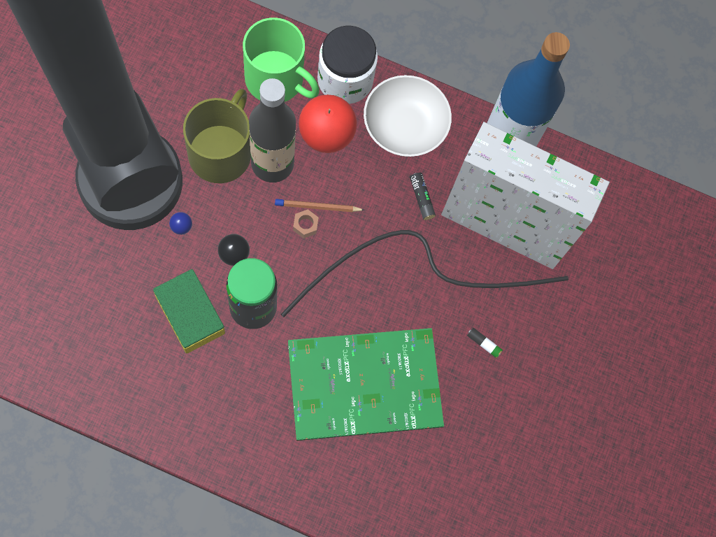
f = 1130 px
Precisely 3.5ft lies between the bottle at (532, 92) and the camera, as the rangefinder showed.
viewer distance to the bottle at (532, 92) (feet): 3.5
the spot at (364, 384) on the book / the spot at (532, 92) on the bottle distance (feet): 1.1
